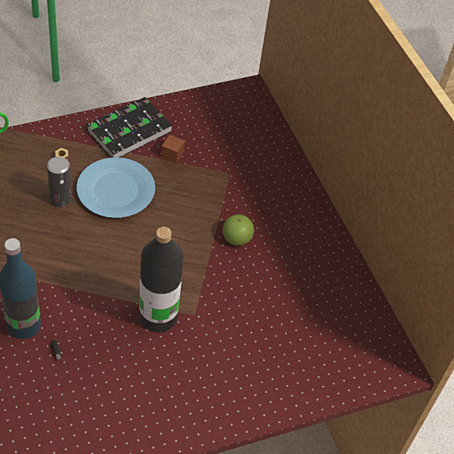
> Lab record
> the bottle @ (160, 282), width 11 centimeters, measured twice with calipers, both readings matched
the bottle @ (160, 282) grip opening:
11 centimeters
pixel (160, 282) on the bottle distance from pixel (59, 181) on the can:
56 centimeters
